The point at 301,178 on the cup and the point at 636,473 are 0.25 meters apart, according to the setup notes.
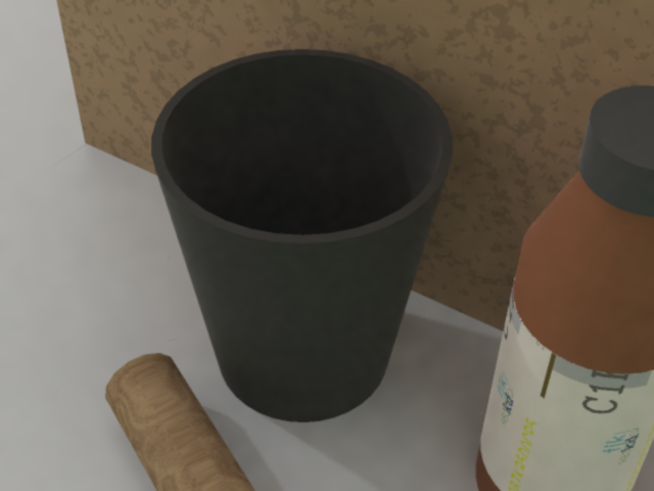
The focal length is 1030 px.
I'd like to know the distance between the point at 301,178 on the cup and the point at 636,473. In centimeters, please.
25 cm.
